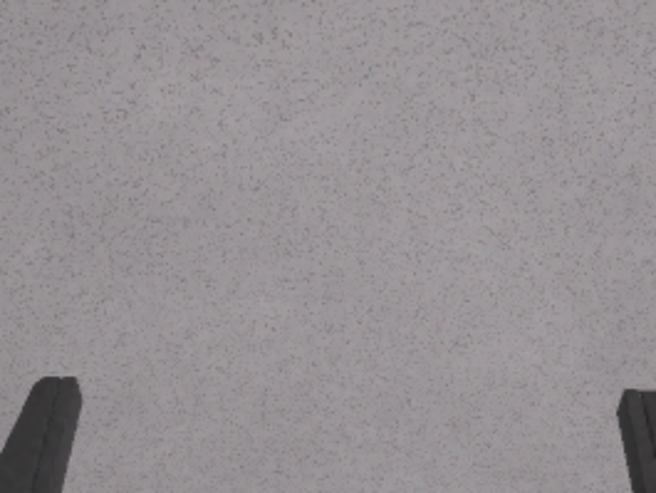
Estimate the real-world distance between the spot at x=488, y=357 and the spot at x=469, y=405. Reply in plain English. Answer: I get 25 mm.
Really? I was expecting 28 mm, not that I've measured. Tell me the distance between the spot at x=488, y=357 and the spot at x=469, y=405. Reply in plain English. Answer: My estimate is 25 mm.
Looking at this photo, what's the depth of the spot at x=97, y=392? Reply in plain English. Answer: About 370 mm from the camera.
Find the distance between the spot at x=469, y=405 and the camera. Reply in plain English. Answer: That's 395 mm.
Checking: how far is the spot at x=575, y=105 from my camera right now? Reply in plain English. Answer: About 312 mm from the camera.
